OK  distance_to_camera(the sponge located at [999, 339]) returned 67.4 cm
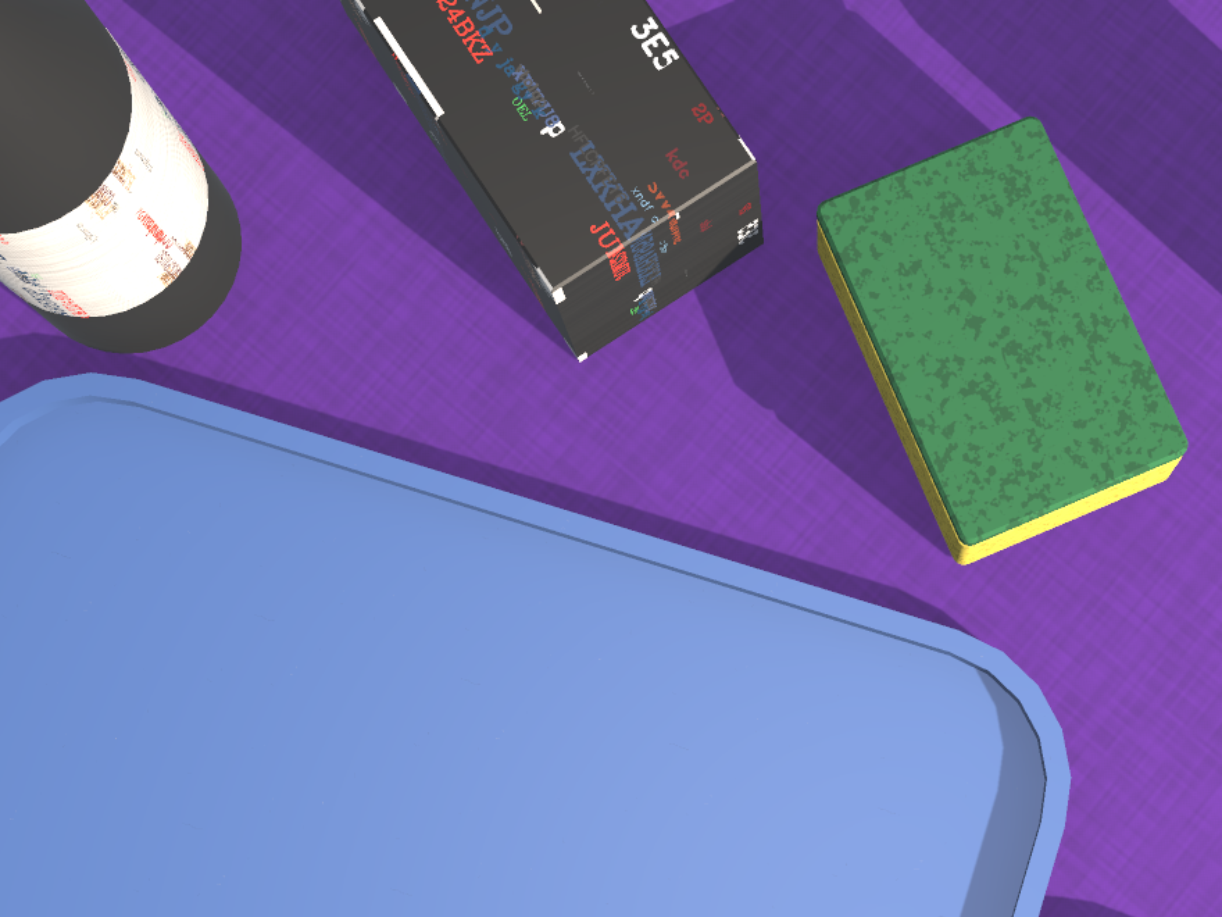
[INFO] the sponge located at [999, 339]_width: 6.6 cm
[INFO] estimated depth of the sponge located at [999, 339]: 67.4 cm
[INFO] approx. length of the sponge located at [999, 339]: 10 cm
